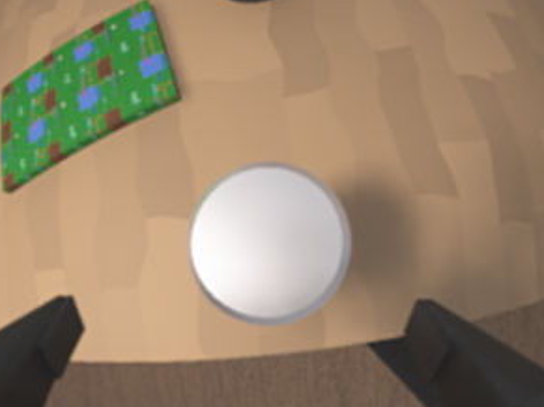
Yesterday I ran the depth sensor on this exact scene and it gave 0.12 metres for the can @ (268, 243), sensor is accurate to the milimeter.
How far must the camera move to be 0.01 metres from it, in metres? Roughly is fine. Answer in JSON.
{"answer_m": 0.11}
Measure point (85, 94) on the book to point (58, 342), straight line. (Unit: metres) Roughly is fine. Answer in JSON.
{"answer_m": 0.28}
